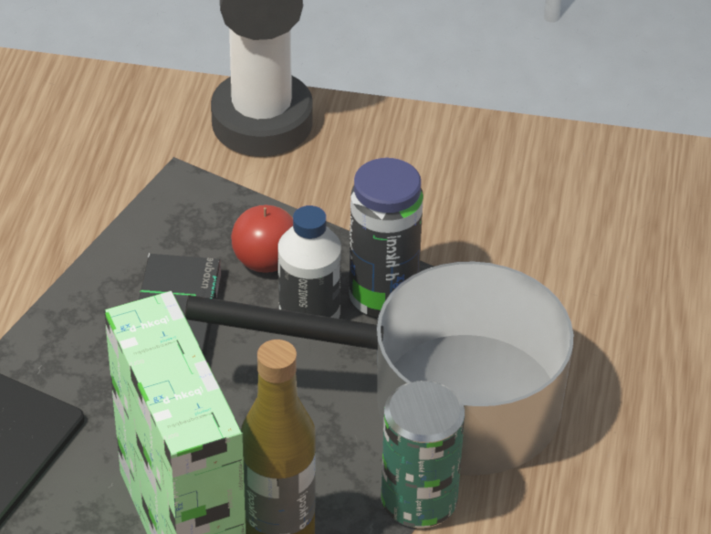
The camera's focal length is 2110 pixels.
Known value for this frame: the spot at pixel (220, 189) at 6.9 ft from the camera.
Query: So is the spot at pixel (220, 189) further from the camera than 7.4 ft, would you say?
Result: no
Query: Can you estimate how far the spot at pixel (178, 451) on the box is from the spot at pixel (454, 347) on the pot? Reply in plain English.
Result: Straight line: 1.4 ft.
